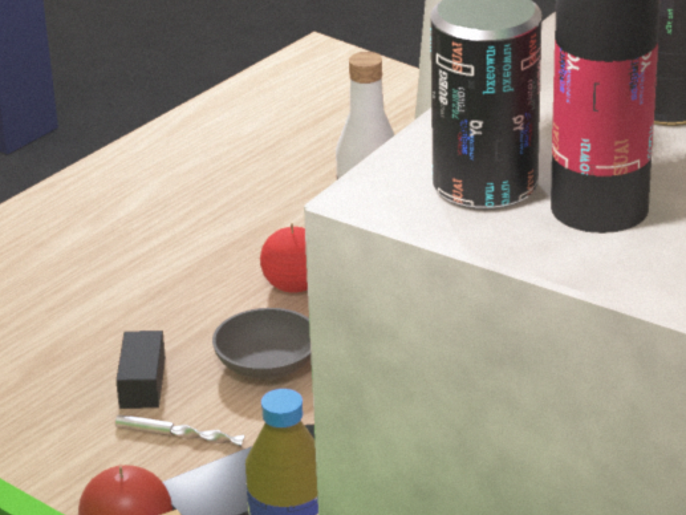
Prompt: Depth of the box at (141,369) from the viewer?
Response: 1.87 m

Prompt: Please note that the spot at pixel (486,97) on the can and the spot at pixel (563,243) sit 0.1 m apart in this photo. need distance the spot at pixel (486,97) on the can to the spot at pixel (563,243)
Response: 0.1 m

